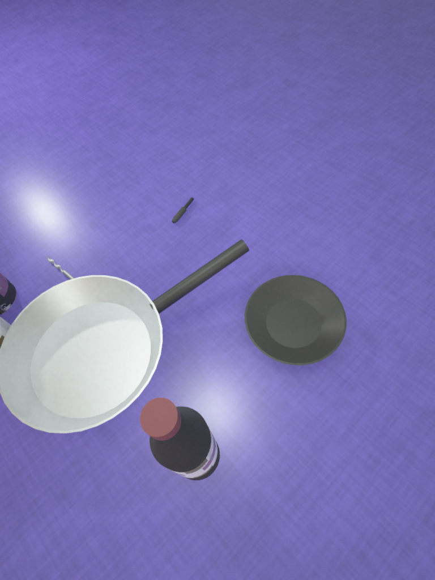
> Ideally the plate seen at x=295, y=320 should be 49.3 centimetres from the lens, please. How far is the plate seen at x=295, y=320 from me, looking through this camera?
57.3 centimetres
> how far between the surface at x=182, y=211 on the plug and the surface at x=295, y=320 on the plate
29.6 centimetres
